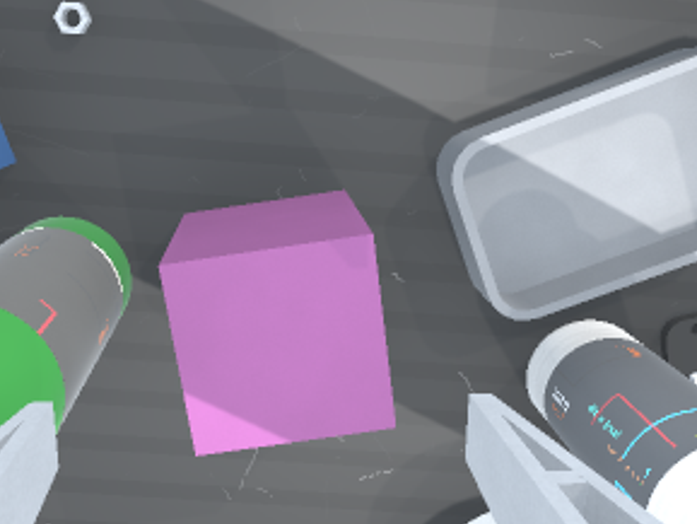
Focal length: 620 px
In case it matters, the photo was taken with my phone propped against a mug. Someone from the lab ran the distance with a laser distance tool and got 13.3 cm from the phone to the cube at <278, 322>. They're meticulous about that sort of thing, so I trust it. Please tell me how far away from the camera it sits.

13.3 cm

